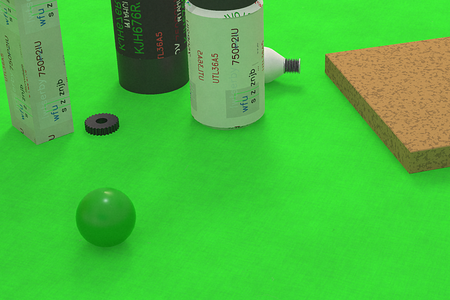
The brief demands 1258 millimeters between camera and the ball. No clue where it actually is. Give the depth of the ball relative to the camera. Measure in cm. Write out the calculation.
Physical size ≈ 4.6 cm
Opposite edges: (84, 238), (127, 195)
Size in the image = √((127 − 84)² + (238 − 195)²) = 61 px
Focal length ≈ 940 px
Distance from the camera = focal length × physical size / size in the image = 940 × 4.6 / 61 = 70.9 cm
